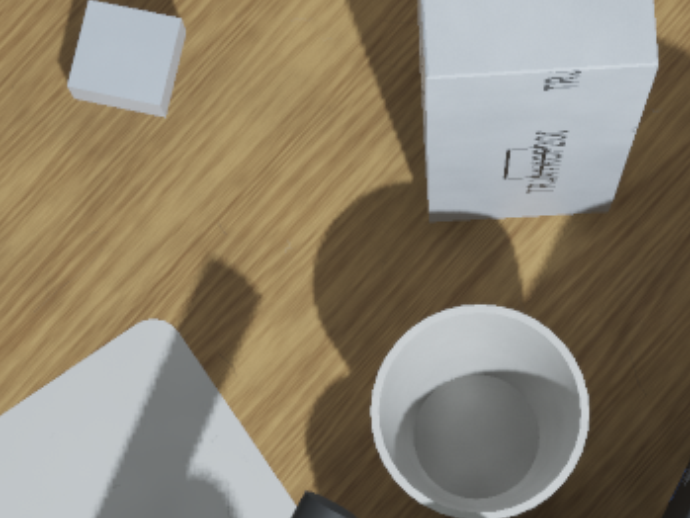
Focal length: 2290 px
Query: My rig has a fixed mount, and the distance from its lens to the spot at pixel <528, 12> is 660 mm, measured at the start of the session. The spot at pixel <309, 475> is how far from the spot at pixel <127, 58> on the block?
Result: Around 168 mm
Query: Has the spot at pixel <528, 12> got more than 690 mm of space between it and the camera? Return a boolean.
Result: False
